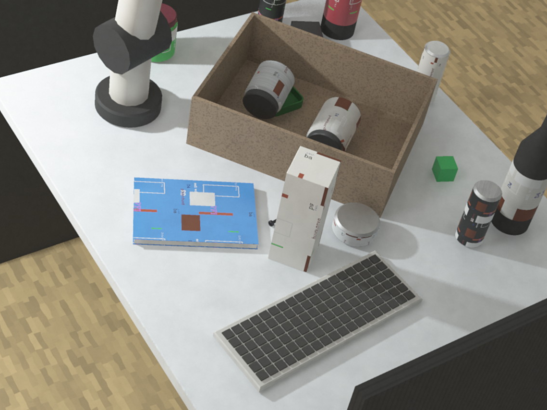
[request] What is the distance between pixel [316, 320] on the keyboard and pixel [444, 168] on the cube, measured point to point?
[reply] 0.46 m.
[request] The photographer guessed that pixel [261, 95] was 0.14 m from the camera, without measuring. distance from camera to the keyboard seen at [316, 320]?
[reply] 1.91 m.
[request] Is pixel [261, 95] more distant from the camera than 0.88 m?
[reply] Yes.
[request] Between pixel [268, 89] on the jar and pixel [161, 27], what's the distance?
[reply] 0.24 m.
